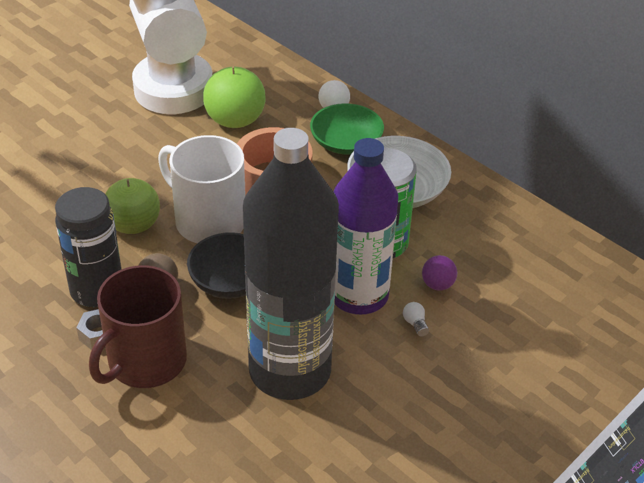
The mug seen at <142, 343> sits 108.4cm from the camera.
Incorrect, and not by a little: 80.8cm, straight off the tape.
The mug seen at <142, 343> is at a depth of 80.8cm.
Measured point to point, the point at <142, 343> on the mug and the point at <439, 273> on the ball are 25.6cm apart.
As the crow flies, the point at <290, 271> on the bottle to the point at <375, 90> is 65.9cm.
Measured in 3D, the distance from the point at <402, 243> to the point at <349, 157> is 11.2cm.
